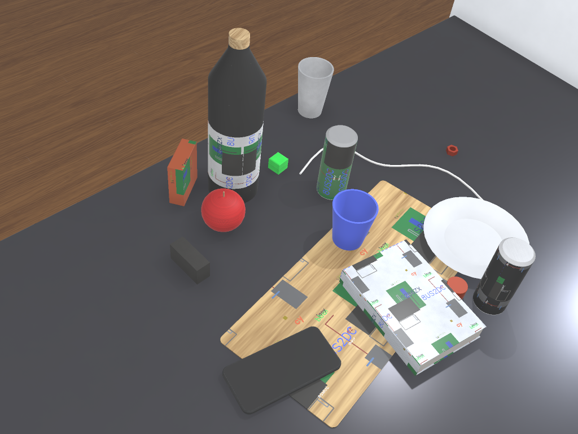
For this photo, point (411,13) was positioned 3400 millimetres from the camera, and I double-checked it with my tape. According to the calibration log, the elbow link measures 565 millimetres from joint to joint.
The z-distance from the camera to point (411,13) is 3400 millimetres.
